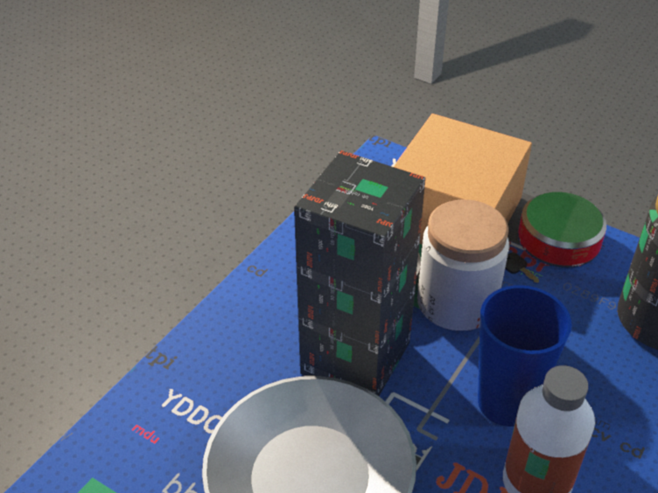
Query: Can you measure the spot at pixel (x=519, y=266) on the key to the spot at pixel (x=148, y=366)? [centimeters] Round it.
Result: 37 cm
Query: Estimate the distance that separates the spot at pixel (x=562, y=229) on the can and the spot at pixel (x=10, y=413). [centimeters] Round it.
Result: 116 cm
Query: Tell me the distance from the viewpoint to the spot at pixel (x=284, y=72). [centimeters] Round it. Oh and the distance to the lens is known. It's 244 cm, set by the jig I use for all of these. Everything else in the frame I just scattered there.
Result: 244 cm
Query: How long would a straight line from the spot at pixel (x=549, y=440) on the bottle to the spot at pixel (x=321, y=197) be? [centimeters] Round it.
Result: 24 cm
